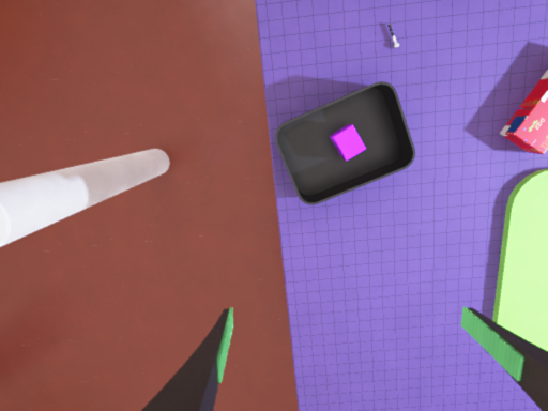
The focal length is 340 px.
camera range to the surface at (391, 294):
20.2 in.
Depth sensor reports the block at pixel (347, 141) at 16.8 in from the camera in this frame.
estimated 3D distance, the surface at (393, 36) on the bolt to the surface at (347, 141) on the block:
5.6 in.
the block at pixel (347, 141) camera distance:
16.8 in.
